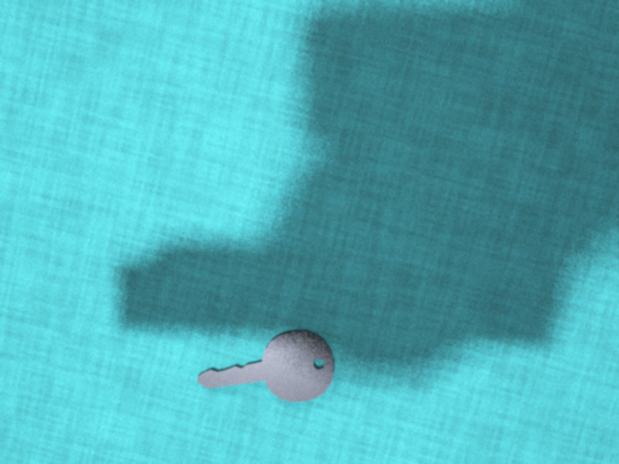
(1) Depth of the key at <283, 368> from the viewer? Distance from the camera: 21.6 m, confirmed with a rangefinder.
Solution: That 21.6 m doesn't fit this picture. I'd estimate 21.6 cm.
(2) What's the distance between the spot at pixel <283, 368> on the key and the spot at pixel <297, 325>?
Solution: 1.6 cm.
